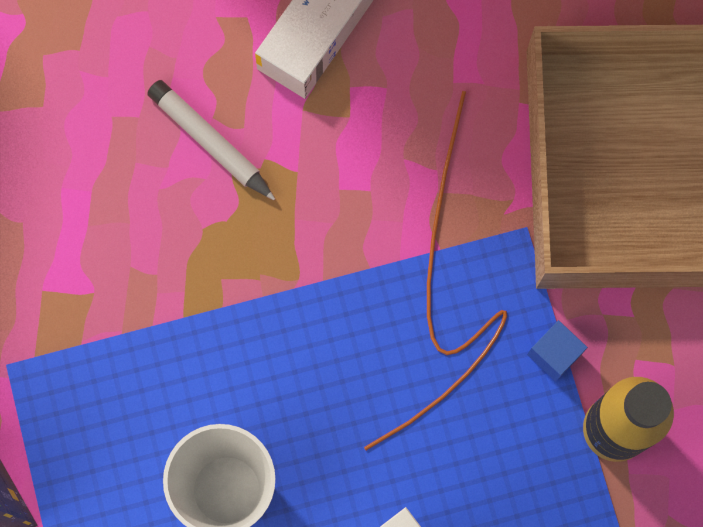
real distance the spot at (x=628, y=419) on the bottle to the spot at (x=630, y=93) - 30 cm
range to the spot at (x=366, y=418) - 121.9 cm
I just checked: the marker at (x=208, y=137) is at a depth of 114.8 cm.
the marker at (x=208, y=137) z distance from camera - 114.8 cm
